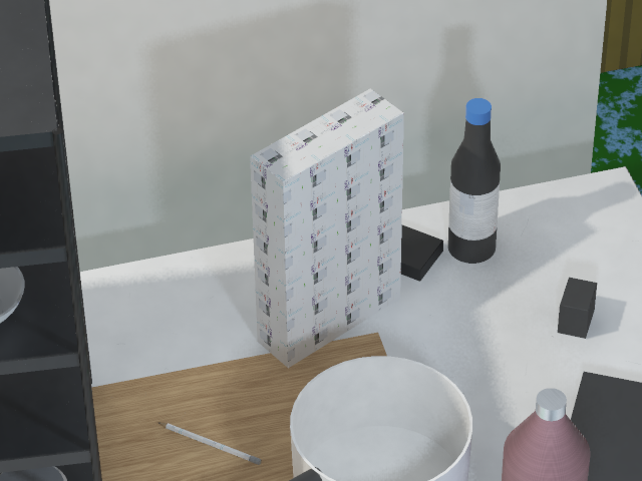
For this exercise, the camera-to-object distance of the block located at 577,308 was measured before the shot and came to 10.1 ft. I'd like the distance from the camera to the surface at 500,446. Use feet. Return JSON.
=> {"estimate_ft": 9.8}
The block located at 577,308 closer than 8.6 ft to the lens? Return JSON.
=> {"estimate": false}
